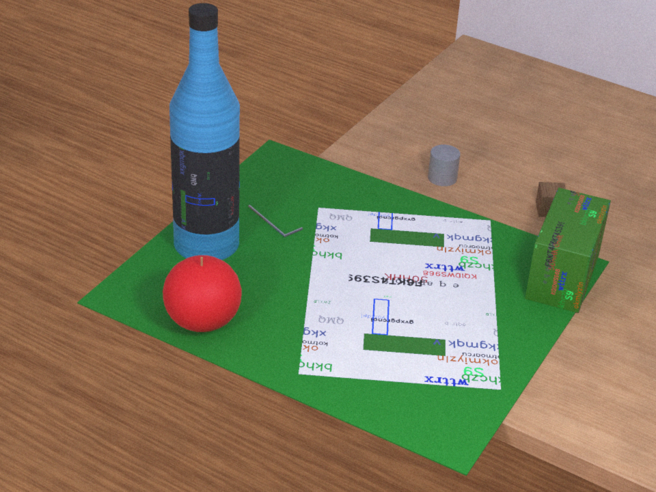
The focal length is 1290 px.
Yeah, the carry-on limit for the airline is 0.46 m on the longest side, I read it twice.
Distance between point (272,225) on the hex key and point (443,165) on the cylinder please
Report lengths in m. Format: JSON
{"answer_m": 0.23}
